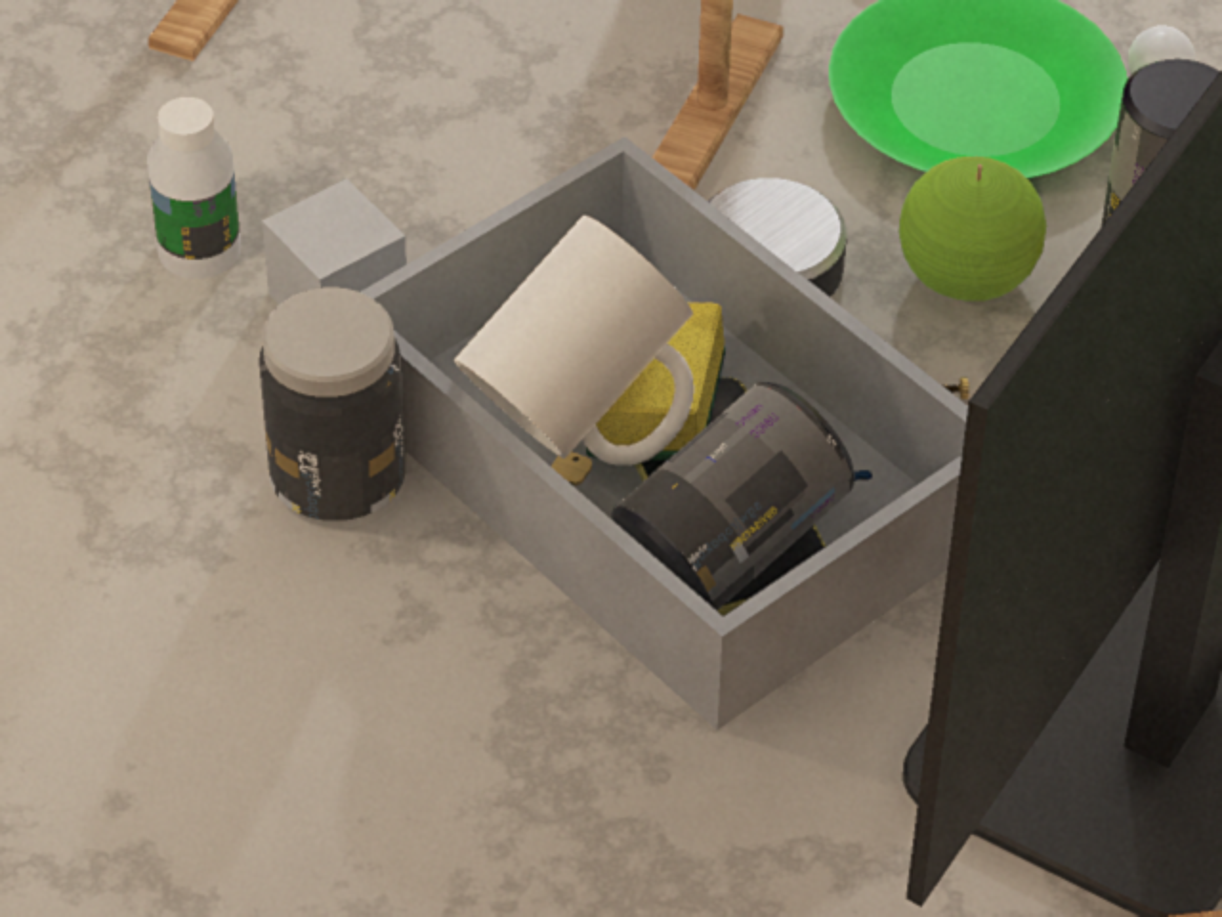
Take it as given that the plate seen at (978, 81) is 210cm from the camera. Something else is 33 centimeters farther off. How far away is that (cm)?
243
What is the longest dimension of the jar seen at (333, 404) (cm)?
12
